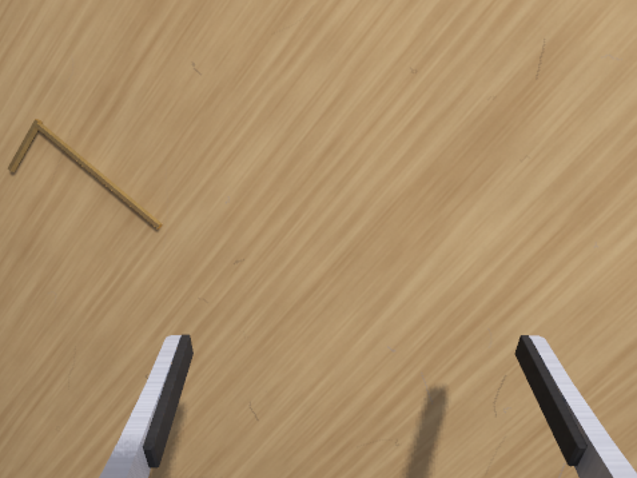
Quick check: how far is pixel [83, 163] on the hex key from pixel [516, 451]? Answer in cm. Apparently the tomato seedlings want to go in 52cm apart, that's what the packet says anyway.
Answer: 18.9cm
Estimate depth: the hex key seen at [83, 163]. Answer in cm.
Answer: 18.3cm
